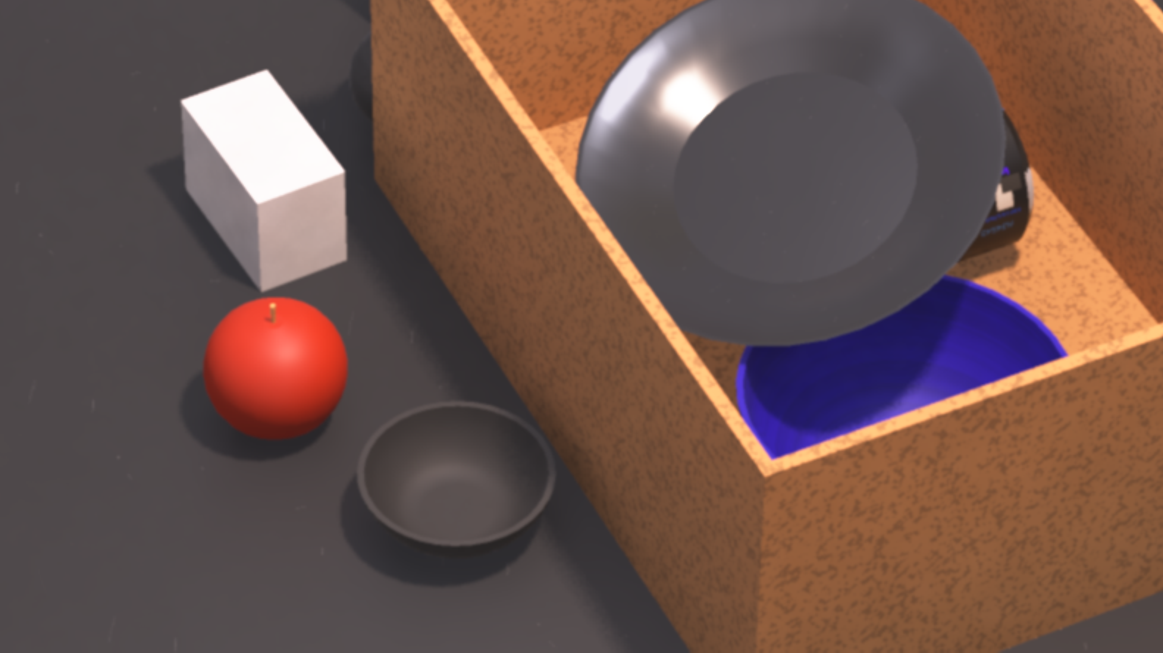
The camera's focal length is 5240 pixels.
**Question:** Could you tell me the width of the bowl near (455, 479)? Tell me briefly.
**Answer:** Looks like 0.3 feet.

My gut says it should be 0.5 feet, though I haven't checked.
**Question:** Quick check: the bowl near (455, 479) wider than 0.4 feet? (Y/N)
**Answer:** N

